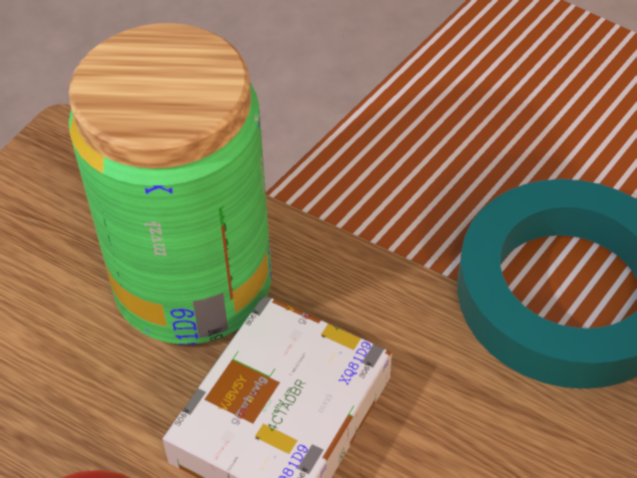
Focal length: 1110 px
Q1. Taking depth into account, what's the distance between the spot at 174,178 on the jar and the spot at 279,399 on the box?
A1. around 120 mm

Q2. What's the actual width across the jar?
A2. around 80 mm

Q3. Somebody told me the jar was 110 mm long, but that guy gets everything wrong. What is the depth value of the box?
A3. around 514 mm

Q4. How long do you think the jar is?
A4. around 159 mm

